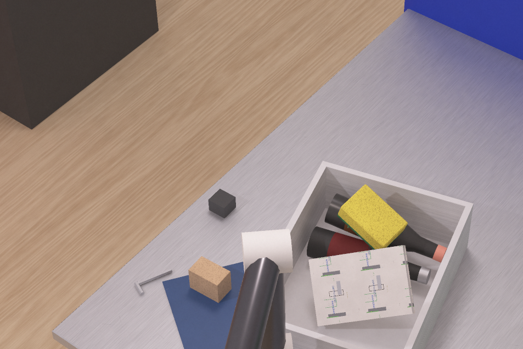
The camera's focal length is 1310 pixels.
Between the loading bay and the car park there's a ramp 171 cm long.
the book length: 18 cm
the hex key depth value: 247 cm
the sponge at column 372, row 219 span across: 11 cm
